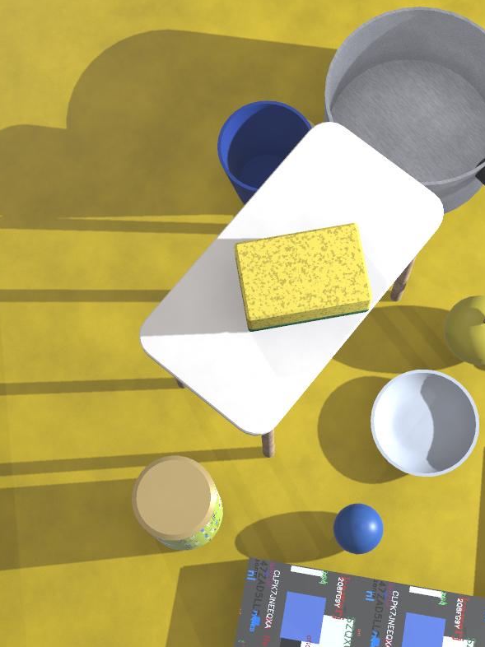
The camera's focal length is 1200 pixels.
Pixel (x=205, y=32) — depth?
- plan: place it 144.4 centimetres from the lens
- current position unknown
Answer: roughly 117.2 centimetres
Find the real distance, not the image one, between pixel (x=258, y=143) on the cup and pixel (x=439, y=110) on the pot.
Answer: roughly 17.8 centimetres
